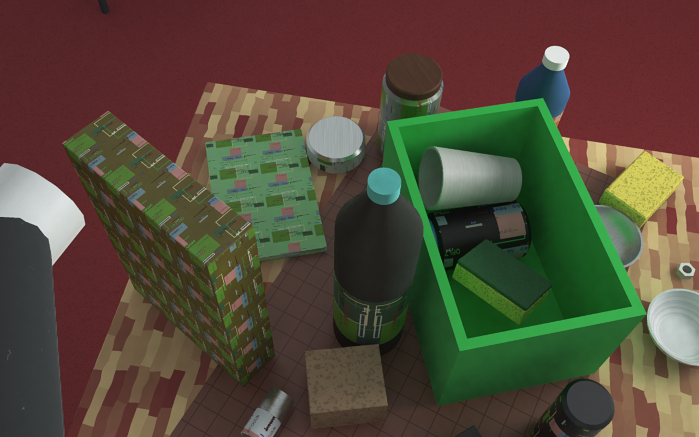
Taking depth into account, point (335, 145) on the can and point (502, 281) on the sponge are 32.3 cm apart.
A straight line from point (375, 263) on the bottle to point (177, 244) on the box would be 18.4 cm long.
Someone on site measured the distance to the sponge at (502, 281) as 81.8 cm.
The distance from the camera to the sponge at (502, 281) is 81.8 cm.
